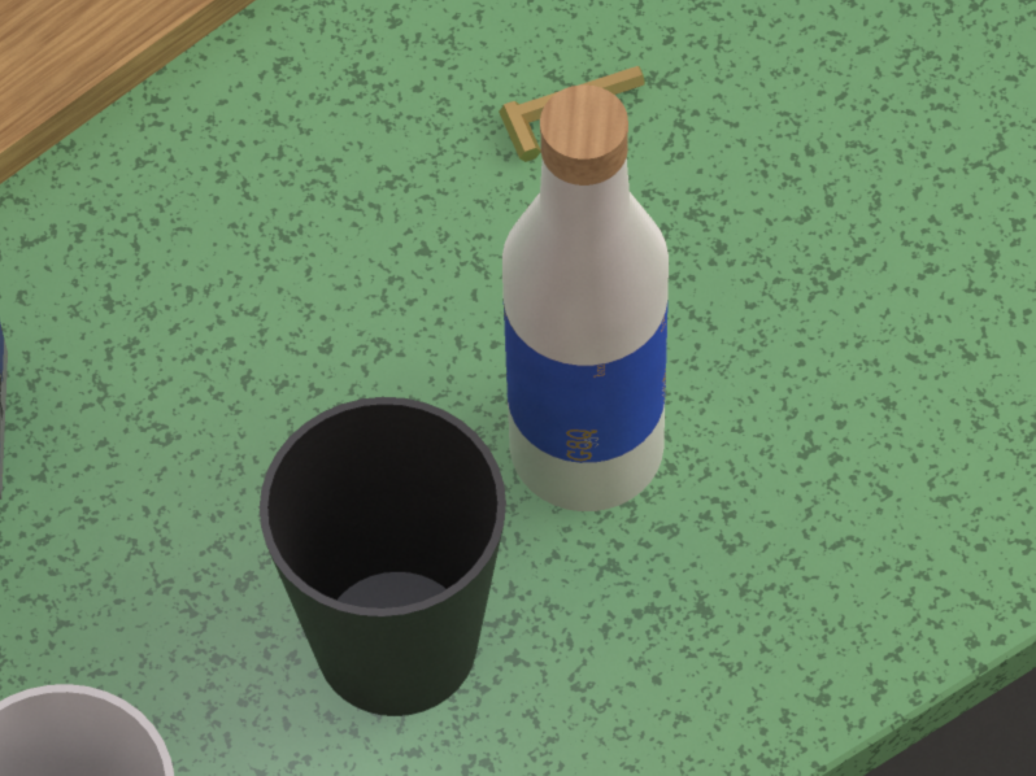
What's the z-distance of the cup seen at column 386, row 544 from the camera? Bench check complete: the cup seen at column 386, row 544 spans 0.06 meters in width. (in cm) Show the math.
Real size = 6.0 cm (as stated)
Edge pixels: (290, 597), (505, 504)
Apparent size = sqrt((505 - 290)^2 + (597 - 504)^2) = 234 px
Focal length: about 4160 px
Distance from the camera = focal length * real size / apparent size = 4160 * 6.0 / 234 = 106.7 cm
